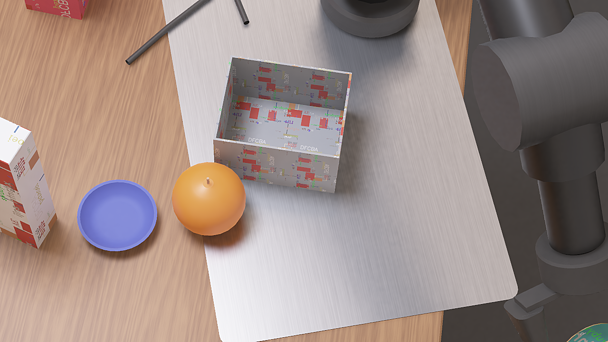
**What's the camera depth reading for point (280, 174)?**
127.7 cm

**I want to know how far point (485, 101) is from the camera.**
97.5 cm

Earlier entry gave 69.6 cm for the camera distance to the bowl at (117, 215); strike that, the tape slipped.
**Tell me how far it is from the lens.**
127.1 cm

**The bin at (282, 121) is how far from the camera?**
132.9 cm

